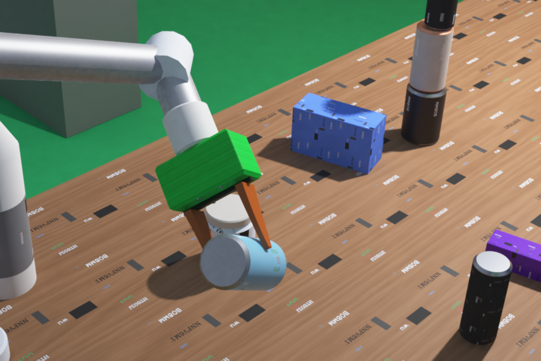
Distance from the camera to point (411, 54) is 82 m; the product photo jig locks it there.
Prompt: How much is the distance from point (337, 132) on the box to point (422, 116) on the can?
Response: 7 inches

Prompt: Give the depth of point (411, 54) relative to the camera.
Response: About 82 inches, going by the photo. Is 82 m a typo?

